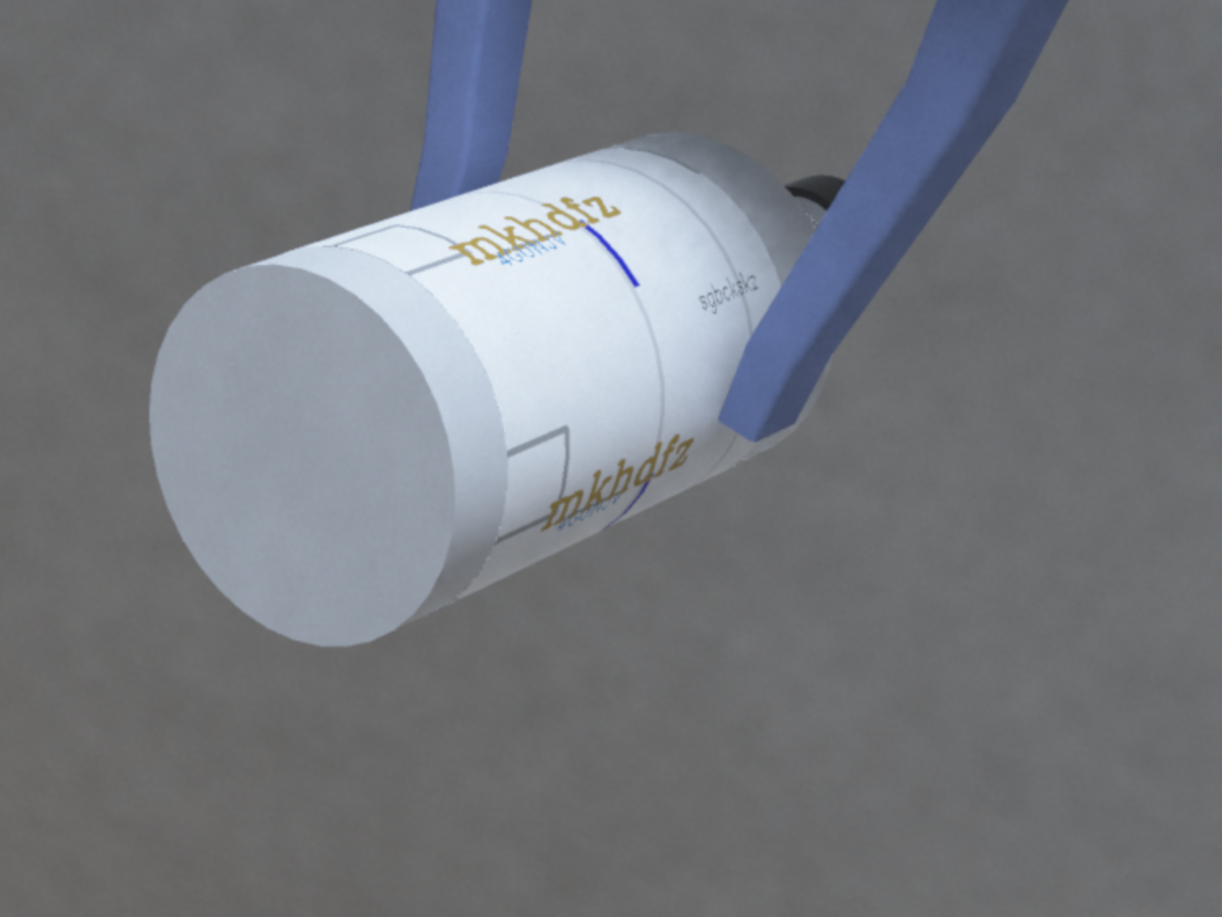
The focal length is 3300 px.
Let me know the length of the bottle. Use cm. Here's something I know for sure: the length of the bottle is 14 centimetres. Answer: 14
